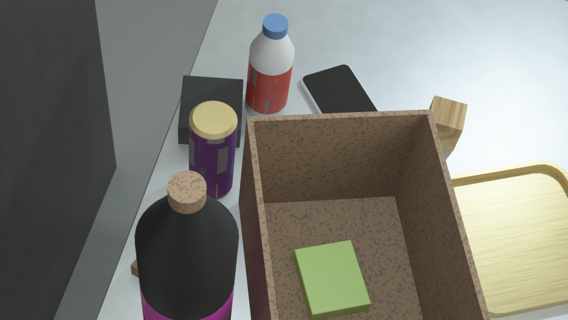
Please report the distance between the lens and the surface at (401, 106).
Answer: 109 centimeters
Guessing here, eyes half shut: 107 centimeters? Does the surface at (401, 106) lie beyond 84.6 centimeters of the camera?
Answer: yes
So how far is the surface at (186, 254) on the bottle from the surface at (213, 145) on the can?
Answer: 25 centimeters
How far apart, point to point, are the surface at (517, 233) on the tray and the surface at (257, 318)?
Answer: 36 centimeters
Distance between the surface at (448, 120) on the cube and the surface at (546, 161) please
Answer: 14 centimeters
